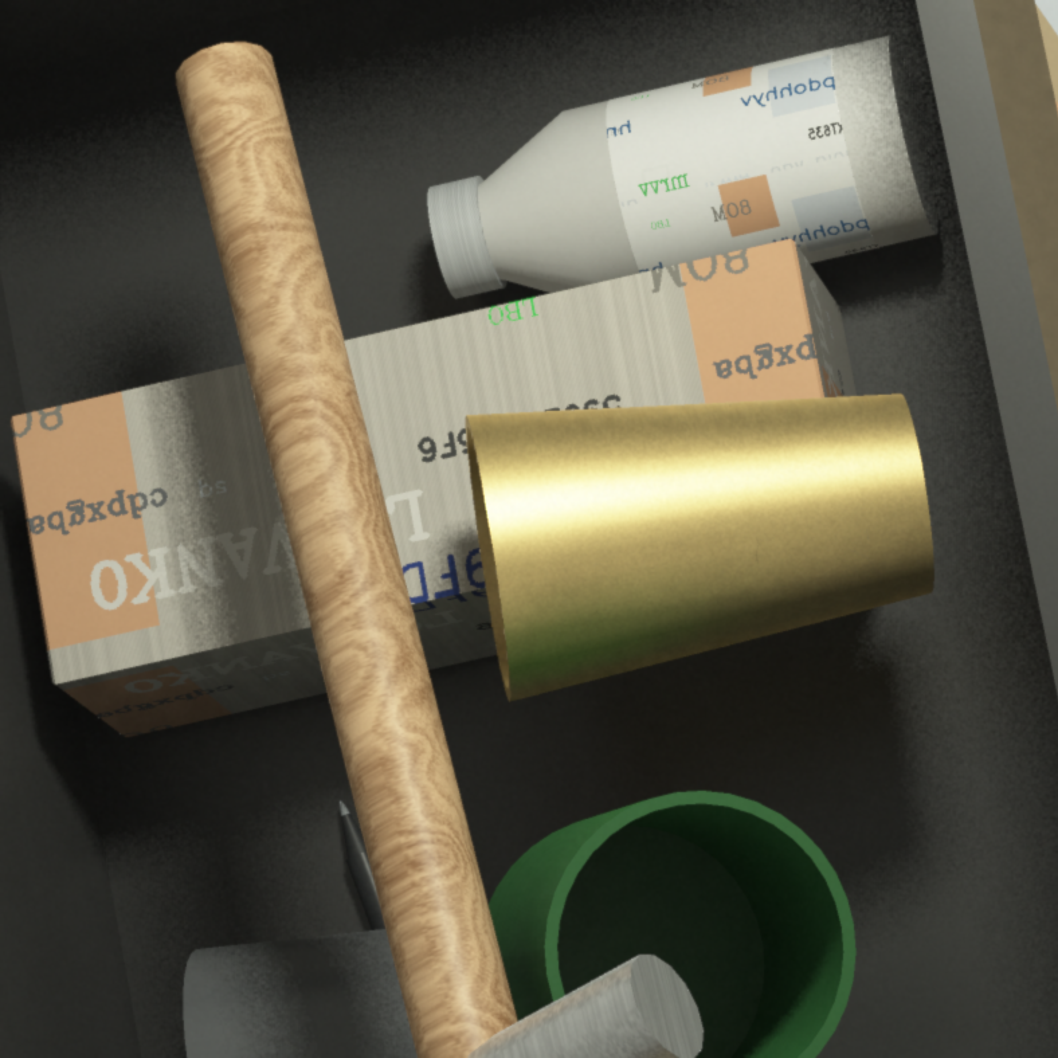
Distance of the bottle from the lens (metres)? 1.93
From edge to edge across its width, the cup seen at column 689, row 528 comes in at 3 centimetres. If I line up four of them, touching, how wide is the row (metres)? 0.12
